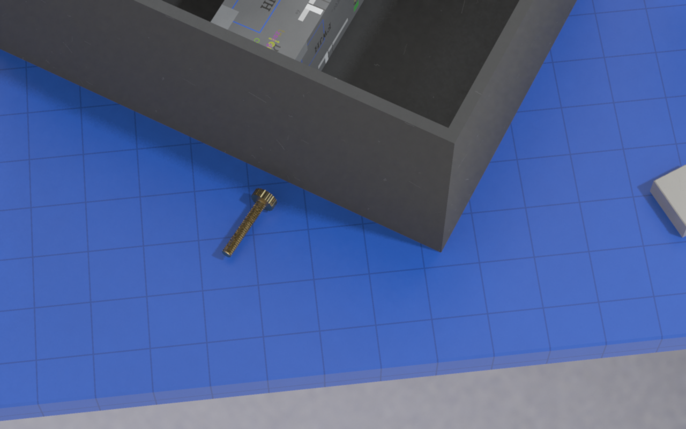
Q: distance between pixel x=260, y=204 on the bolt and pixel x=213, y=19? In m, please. roughly 0.14m
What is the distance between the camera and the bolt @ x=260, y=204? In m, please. roughly 1.27m
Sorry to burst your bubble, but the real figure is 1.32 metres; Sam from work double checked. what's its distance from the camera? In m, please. 1.32m
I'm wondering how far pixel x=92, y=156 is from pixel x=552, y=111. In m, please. roughly 0.37m
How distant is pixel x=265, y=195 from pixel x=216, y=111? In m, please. roughly 0.08m
